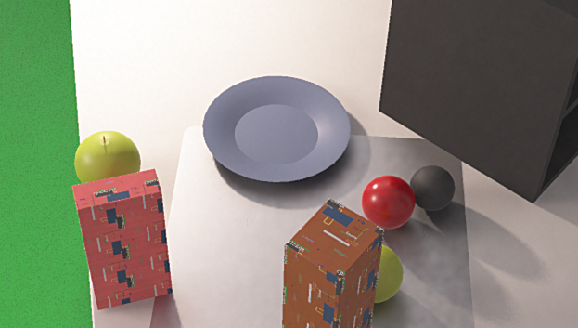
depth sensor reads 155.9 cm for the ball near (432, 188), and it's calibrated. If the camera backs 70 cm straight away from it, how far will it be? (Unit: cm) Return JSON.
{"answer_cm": 225.9}
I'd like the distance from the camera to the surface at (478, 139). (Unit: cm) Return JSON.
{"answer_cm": 162.6}
